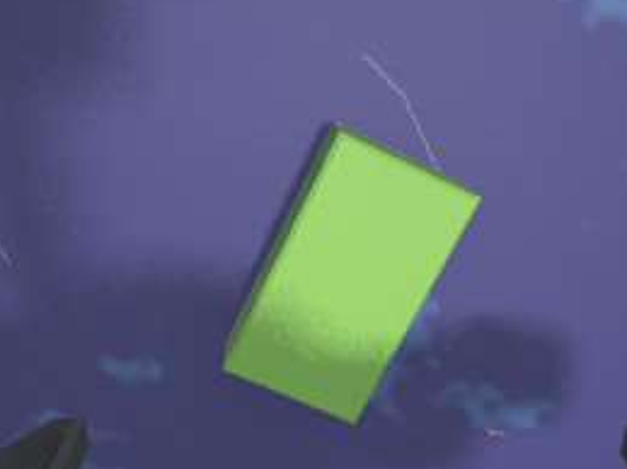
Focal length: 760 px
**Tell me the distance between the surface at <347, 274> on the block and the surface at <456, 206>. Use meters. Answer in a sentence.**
The segment joining the surface at <347, 274> on the block and the surface at <456, 206> has a length of 0.03 meters.

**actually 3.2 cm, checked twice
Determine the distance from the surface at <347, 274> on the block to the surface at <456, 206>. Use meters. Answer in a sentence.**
Between the surface at <347, 274> on the block and the surface at <456, 206>, the distance is 0.032 meters.

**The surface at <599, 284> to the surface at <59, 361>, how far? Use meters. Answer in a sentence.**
In the real scene, the surface at <599, 284> and the surface at <59, 361> are separated by 0.158 meters, point to point.

